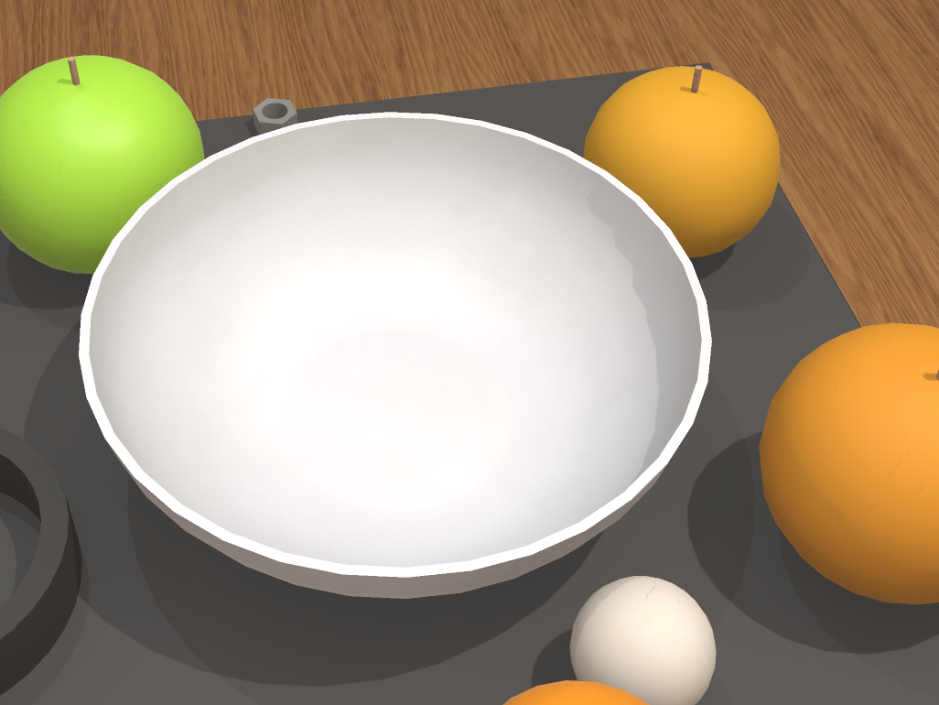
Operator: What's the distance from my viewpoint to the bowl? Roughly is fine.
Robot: Depth: 47 cm.
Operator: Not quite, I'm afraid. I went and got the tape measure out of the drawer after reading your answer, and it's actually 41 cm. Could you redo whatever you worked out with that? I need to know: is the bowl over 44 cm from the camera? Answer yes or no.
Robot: No.
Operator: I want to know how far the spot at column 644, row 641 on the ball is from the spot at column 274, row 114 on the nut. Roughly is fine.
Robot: Straight line: 25 cm.
